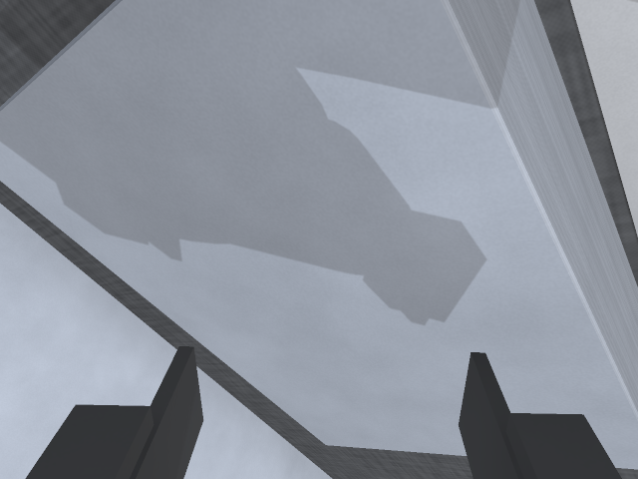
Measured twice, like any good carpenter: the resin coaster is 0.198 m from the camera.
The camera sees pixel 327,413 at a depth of 0.213 m.
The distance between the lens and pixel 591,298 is 0.115 m.
